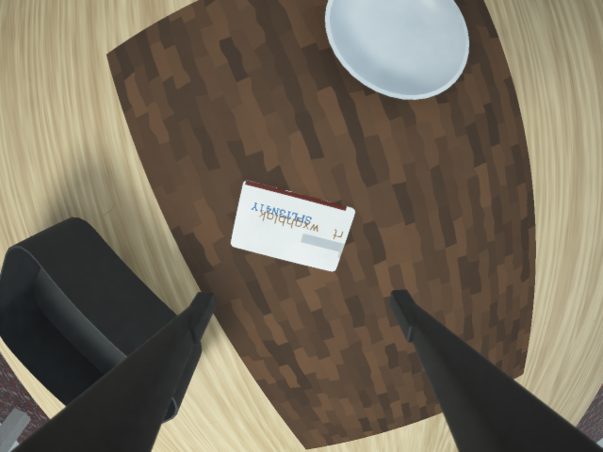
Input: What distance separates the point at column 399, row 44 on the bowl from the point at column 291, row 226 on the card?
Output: 160mm
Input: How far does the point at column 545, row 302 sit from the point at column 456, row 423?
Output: 318mm
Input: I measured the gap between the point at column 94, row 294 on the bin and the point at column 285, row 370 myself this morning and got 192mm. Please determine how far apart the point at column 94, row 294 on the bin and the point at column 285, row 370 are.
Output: 192mm
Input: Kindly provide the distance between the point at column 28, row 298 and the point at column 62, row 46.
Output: 287mm
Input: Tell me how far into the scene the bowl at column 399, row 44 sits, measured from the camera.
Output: 178mm
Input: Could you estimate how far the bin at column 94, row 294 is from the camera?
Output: 187mm
